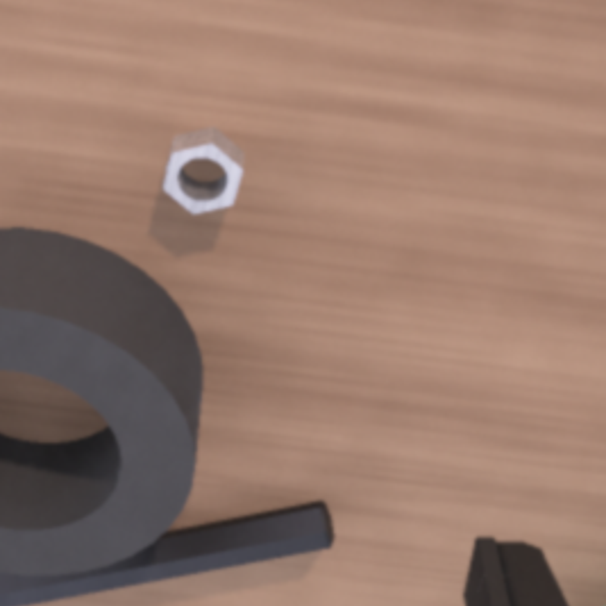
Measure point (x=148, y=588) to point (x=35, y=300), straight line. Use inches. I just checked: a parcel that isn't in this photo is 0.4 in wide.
3.2 in.
